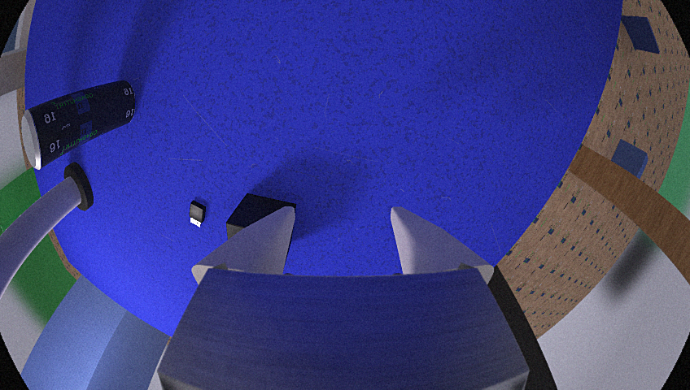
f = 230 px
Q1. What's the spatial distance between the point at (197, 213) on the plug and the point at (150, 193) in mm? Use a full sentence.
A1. Going straight from the point at (197, 213) on the plug to the point at (150, 193) covers 85 millimeters.

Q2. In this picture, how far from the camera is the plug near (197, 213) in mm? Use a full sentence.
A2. Seen from the camera, the plug near (197, 213) lies at a depth of 226 millimeters.

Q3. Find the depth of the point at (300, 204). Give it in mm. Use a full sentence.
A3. The point at (300, 204) sits 226 millimeters from the camera.

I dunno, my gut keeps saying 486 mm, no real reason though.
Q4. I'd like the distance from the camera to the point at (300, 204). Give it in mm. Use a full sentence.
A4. The scene depth at the point at (300, 204) is 226 millimeters.

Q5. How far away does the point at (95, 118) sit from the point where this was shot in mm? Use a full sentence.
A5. Relative to the camera, the point at (95, 118) sits at a depth of 113 millimeters.

